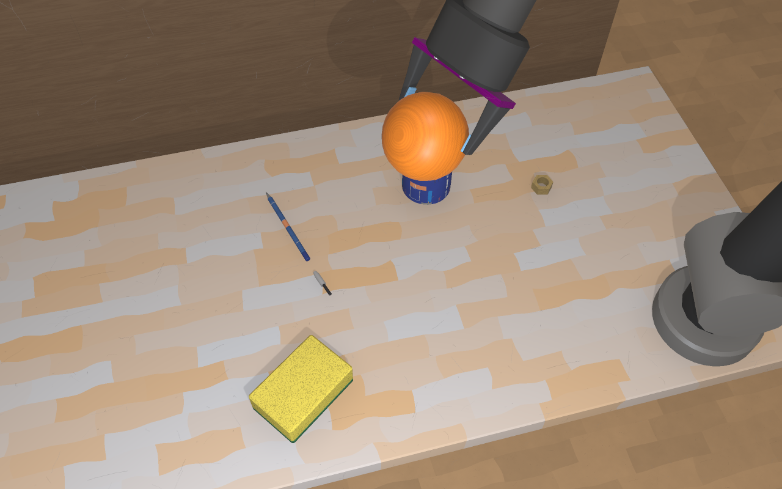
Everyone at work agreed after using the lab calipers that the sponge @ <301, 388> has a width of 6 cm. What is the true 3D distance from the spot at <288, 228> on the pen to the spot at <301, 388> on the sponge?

About 20.3 cm.

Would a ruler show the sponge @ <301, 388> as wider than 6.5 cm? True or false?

False.

